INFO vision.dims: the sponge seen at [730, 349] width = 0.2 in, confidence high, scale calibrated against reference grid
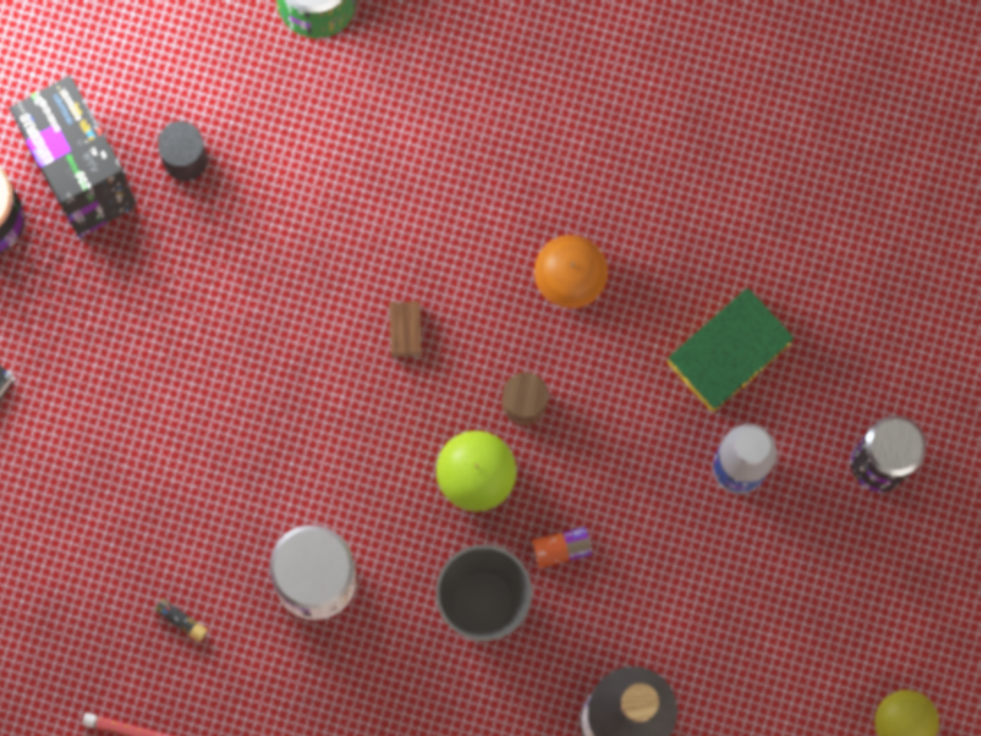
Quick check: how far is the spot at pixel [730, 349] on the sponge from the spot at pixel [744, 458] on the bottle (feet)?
0.6 feet
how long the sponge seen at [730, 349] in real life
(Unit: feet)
0.3 feet
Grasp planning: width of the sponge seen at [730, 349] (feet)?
I think there's been a mix-up: it looks like 0.2 feet, not 0.2 in.
